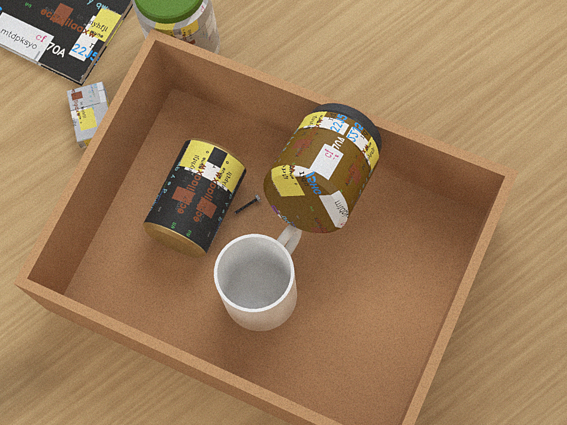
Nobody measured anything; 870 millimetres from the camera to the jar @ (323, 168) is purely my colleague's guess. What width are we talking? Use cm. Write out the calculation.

Distance from the camera ~ 93.1 cm
Opposite edges: (285, 145), (363, 189)
Size in the image = sqrt((363 - 285)**2 + (189 - 145)**2) = 90 px
Focal length ~ 970 px
True size = distance from the camera * size in the image / focal length = 93.1 * 90 / 970 = 8.6 cm
